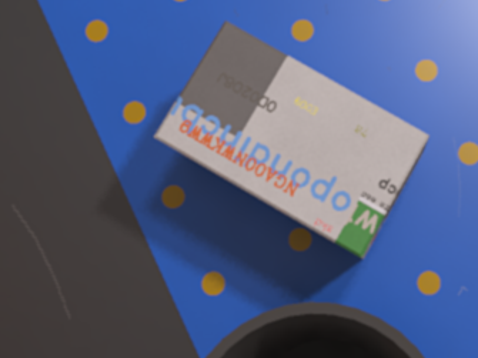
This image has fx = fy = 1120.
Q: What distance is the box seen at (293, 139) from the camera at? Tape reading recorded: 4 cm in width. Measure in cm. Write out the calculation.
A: Physical size = 4.0 cm (from the question)
Endpoints: (258, 198), (328, 78)
Size in pixels = sqrt((328 - 258)^2 + (198 - 78)^2) = 139 px
Depth = focal length * physical size / size in pixels = 1120 * 4.0 / 139 = 32.2 cm
